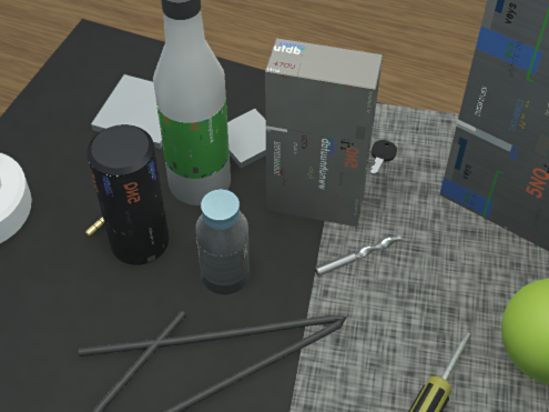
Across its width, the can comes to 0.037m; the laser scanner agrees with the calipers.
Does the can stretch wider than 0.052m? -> No.
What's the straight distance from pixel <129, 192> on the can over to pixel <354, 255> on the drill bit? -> 0.153m.
